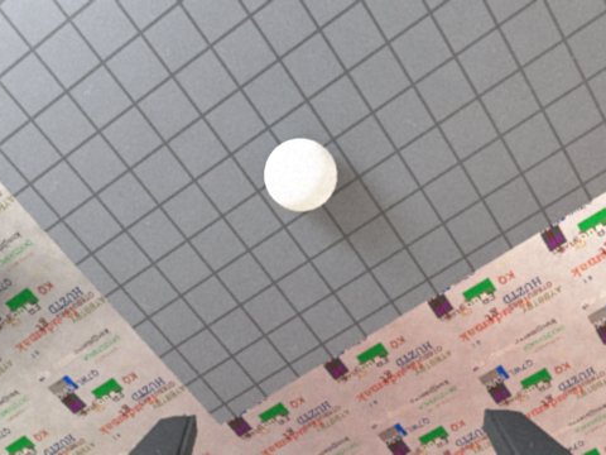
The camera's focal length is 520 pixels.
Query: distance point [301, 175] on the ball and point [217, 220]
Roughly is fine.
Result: around 11 centimeters
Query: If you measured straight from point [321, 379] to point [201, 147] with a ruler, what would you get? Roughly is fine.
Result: around 124 centimeters
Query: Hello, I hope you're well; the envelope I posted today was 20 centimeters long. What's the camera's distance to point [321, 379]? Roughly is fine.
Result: around 156 centimeters
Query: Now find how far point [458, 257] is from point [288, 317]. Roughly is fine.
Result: around 16 centimeters
